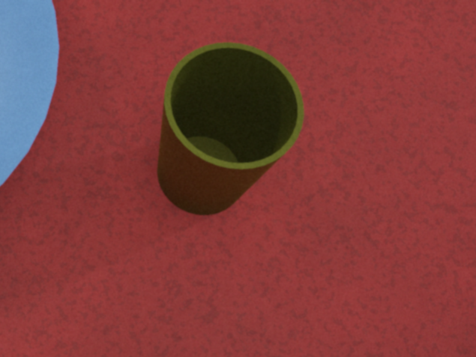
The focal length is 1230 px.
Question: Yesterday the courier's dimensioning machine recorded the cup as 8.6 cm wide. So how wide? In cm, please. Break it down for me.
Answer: True size ~ 8.6 cm (given)
There's nothing to calculate: the width is 8.6 cm.
